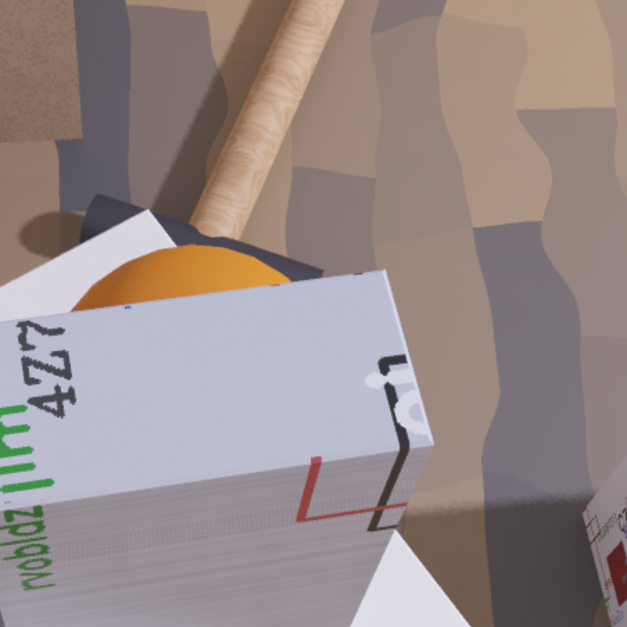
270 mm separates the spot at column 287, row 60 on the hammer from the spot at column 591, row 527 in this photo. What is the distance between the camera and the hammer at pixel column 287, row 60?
approx. 676 mm
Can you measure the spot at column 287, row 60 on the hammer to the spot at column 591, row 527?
270 mm
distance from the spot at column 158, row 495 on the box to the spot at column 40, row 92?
approx. 450 mm
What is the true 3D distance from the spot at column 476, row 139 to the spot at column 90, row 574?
approx. 487 mm
